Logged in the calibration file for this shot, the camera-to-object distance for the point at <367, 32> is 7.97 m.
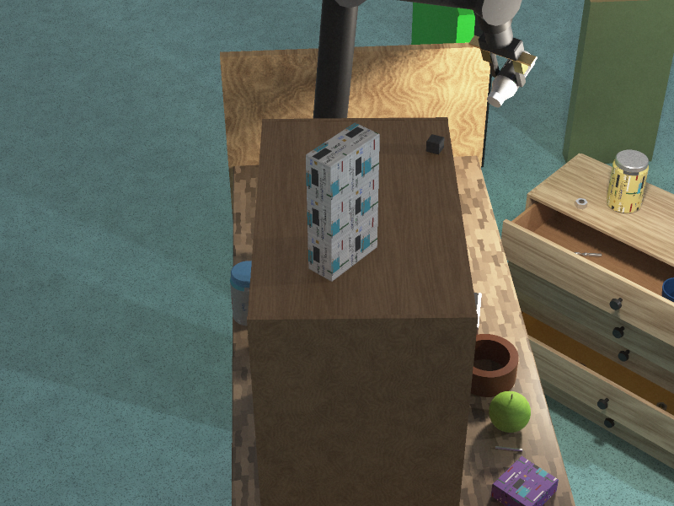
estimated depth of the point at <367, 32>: 7.97 m
